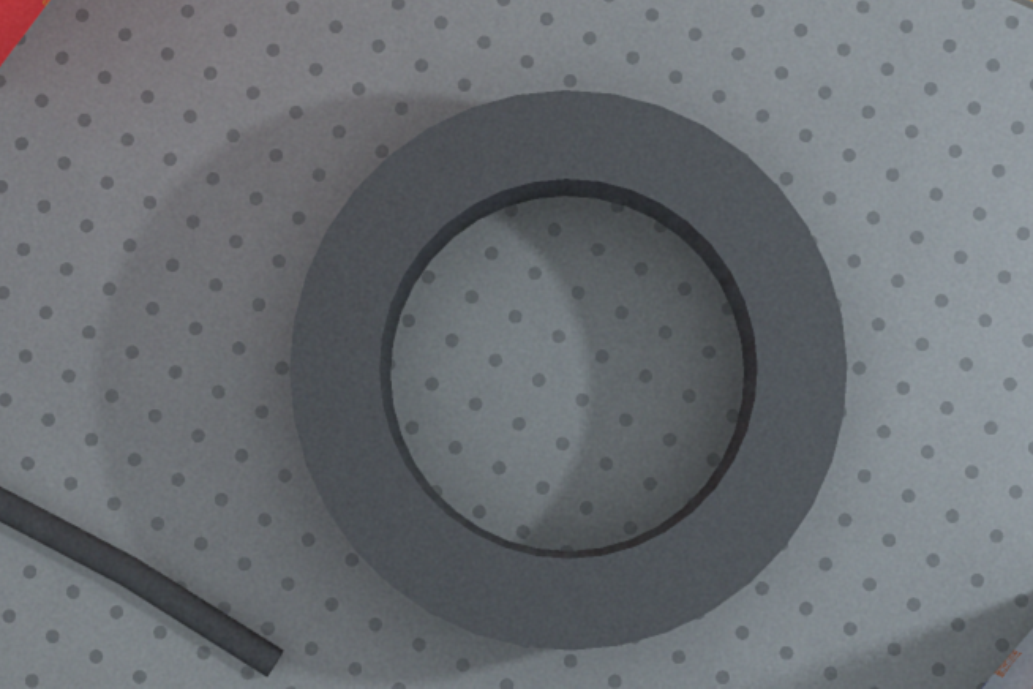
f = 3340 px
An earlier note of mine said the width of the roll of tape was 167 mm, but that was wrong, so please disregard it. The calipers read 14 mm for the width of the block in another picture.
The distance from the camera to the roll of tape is 674 mm.
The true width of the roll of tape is 111 mm.
